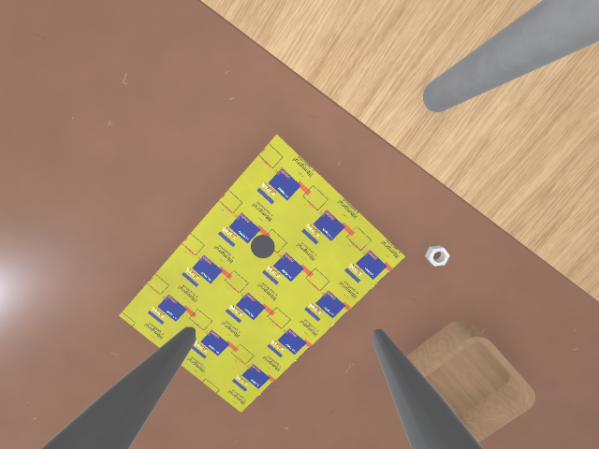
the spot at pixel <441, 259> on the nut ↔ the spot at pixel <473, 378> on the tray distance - 130 mm
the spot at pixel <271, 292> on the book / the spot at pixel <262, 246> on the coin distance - 44 mm
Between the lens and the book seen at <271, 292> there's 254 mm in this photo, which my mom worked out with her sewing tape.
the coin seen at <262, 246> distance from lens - 244 mm
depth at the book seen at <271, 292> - 254 mm
